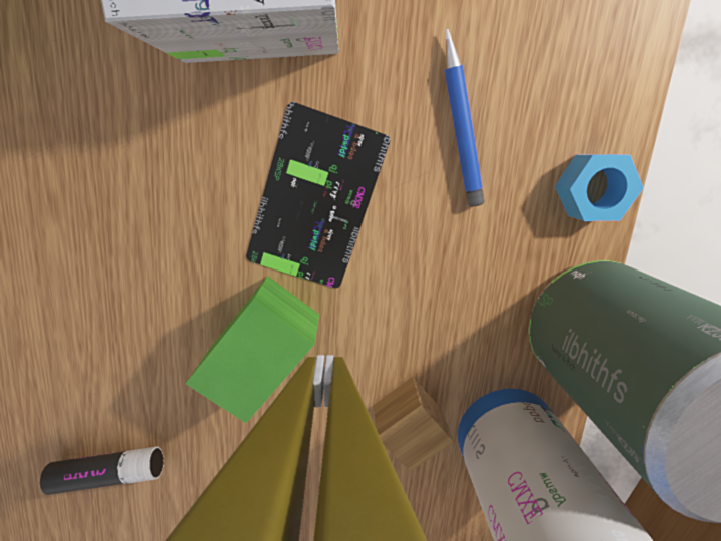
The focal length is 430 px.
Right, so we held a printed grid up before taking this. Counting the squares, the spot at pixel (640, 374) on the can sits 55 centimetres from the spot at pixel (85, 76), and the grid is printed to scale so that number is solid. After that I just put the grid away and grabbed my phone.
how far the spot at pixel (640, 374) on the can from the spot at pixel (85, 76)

55 centimetres

